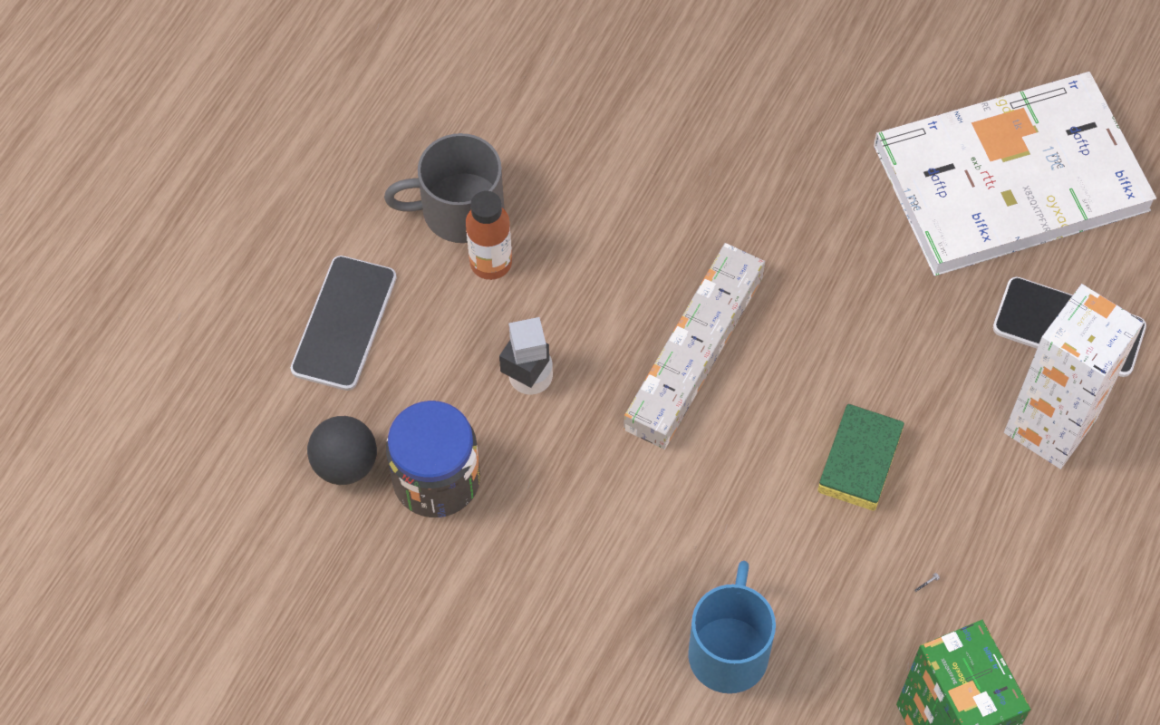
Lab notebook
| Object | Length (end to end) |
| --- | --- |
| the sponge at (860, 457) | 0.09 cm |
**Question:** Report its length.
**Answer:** I think there's been a mix-up: it looks like 0.09 m, not 0.09 cm.

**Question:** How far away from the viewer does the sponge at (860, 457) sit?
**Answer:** Depth: 2.08 m.

